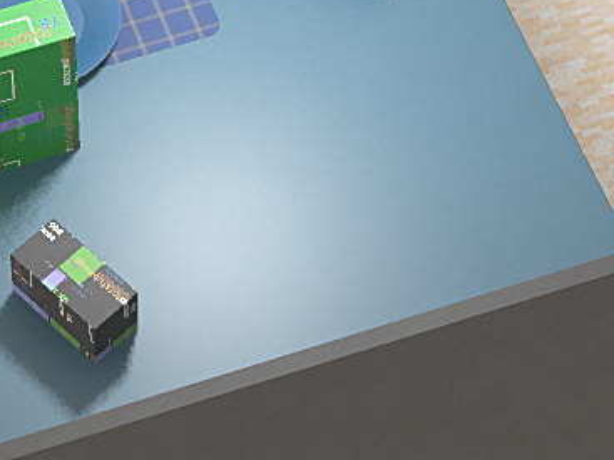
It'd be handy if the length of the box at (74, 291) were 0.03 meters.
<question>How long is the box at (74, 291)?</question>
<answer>0.14 meters</answer>
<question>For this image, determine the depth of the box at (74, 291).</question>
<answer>2.88 meters</answer>
